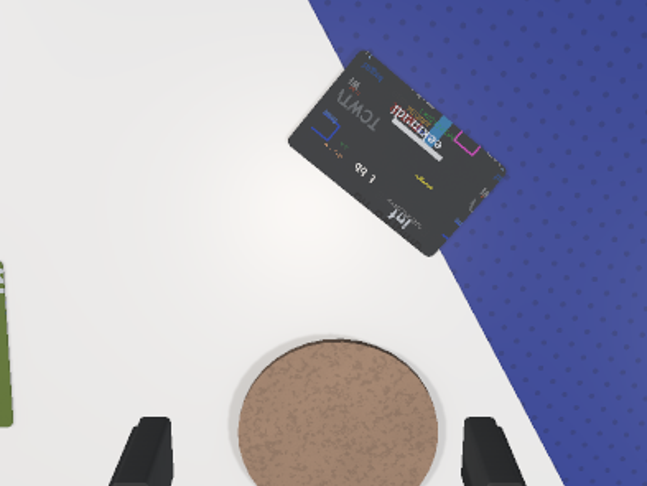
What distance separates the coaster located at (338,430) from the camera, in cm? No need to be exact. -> ~37 centimetres.
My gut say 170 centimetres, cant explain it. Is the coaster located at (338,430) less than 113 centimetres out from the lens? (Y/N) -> Y.
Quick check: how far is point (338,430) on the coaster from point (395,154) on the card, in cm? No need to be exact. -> ~14 centimetres.
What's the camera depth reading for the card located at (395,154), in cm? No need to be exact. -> ~33 centimetres.
